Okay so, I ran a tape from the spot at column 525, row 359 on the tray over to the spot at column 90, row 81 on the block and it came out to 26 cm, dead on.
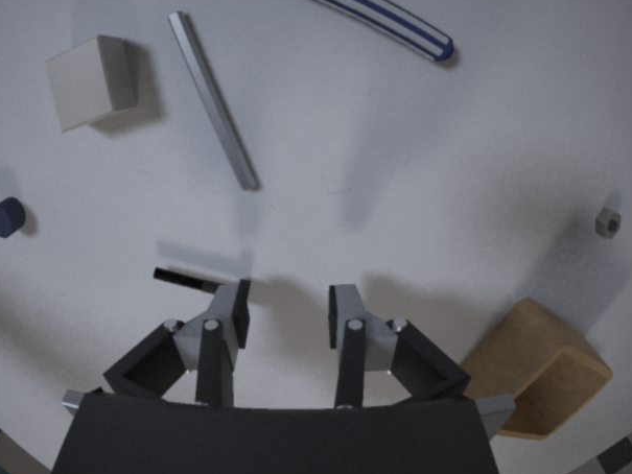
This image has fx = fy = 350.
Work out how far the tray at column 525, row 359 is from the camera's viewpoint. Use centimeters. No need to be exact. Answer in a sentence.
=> The camera is 17 cm from the tray at column 525, row 359.
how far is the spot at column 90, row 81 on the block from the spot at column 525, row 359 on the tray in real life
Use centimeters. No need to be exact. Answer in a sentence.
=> That's given as 26 cm.
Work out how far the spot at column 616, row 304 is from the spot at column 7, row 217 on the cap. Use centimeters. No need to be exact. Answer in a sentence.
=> It comes to 44 cm.
